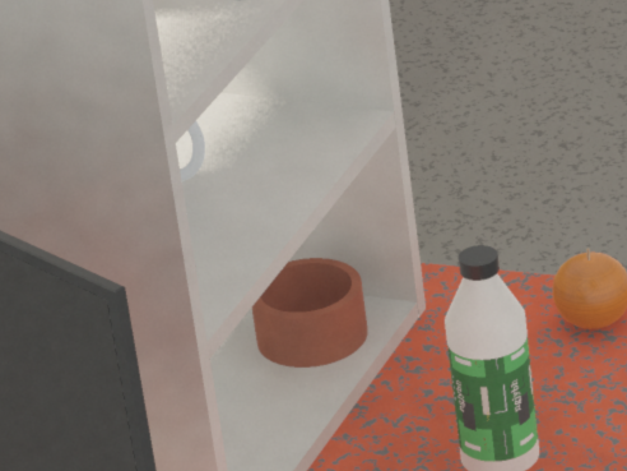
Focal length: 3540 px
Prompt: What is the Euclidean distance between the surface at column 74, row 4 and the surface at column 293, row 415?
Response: roughly 0.5 m

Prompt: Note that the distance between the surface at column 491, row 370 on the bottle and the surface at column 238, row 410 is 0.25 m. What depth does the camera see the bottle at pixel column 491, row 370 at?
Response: roughly 2.71 m

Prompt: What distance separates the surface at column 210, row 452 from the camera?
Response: roughly 2.64 m

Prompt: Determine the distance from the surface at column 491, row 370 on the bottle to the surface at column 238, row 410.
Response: 0.25 m

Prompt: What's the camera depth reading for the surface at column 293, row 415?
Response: roughly 2.85 m

